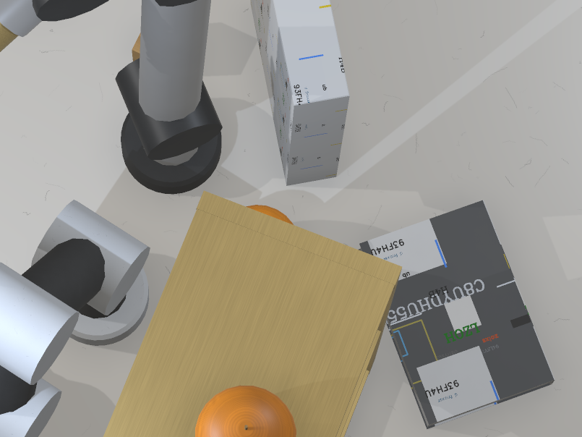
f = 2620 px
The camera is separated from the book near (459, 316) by 8 ft.
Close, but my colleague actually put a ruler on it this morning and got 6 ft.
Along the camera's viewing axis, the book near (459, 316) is 6 ft out.
